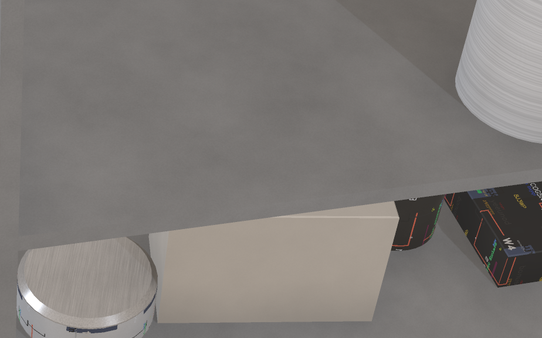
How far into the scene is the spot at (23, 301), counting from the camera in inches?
31.9
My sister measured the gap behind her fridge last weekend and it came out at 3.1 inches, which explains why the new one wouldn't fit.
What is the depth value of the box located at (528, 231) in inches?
36.1
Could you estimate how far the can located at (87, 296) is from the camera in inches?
31.9
